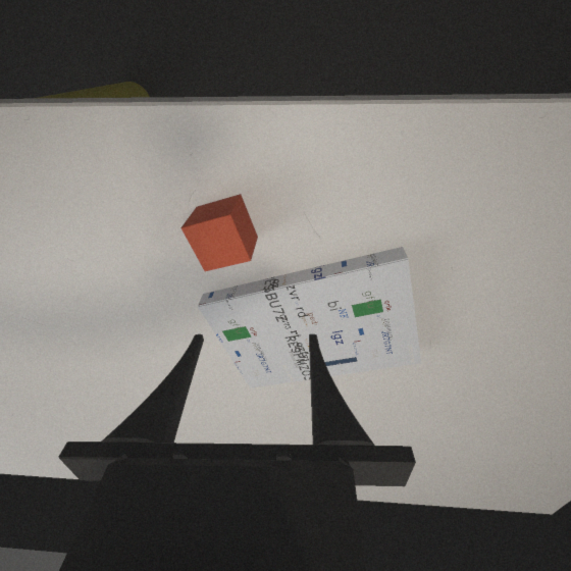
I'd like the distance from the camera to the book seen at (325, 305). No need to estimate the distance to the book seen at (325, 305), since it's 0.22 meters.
0.22 meters

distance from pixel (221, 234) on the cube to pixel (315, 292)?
about 0.08 meters

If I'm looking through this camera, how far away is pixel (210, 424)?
about 0.36 meters

